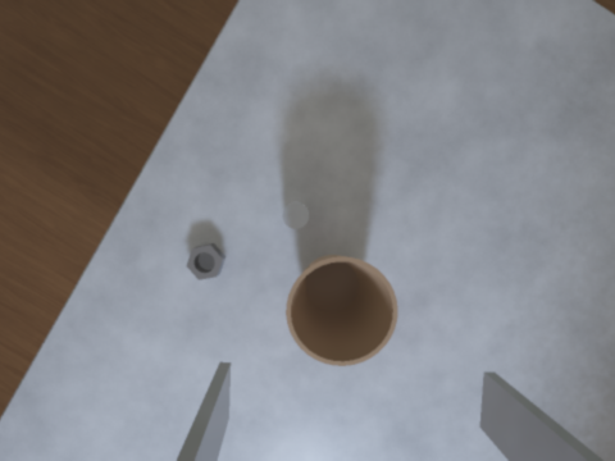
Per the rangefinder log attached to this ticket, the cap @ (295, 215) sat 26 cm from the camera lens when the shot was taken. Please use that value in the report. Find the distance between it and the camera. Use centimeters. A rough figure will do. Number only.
26
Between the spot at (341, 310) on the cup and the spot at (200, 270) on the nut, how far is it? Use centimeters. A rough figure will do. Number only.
11
